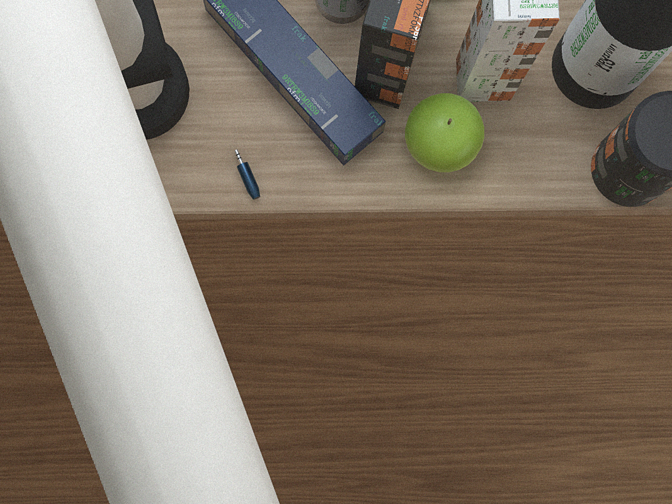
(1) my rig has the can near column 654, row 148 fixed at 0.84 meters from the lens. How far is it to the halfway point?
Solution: 0.42 meters
